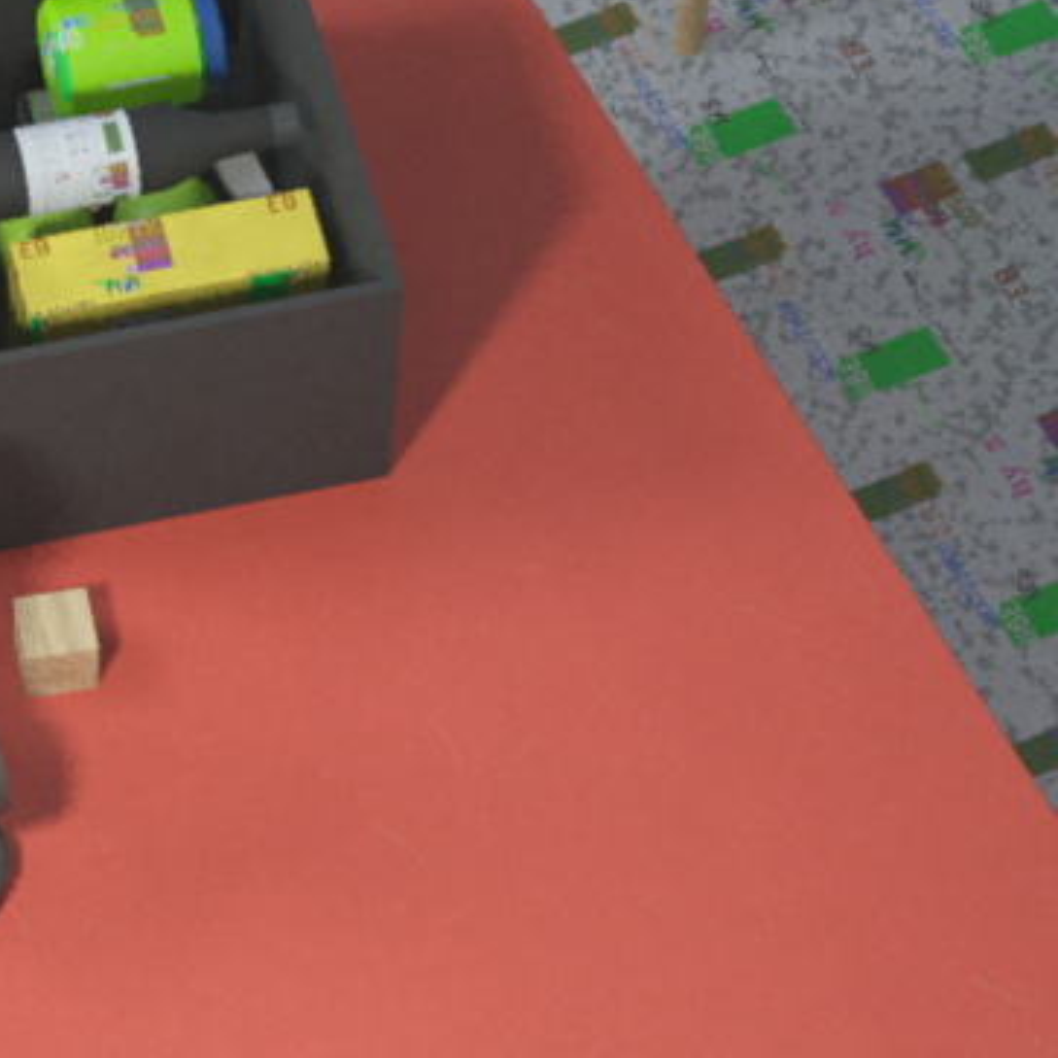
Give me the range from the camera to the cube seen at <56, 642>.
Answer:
3.73 m
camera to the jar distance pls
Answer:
3.88 m
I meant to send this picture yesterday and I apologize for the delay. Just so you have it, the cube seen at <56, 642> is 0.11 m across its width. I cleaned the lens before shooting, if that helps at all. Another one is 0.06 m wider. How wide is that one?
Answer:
0.17 m
